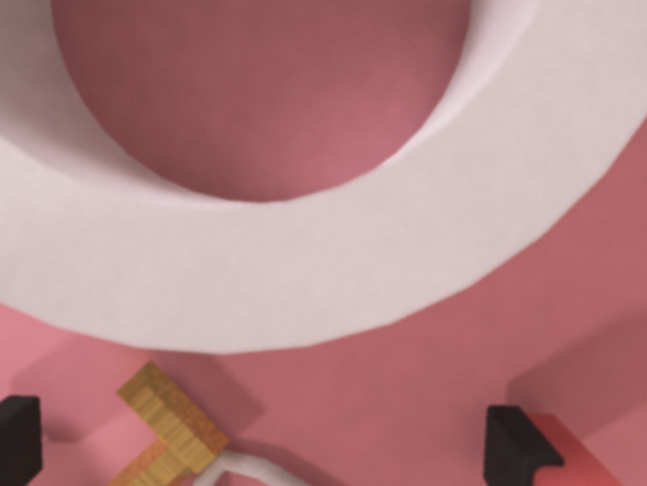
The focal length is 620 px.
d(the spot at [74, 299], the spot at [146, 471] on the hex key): 5.5 cm
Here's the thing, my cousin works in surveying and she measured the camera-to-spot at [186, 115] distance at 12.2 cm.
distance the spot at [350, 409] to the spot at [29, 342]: 6.7 cm
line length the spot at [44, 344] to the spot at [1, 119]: 6.2 cm
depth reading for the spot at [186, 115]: 12.2 cm
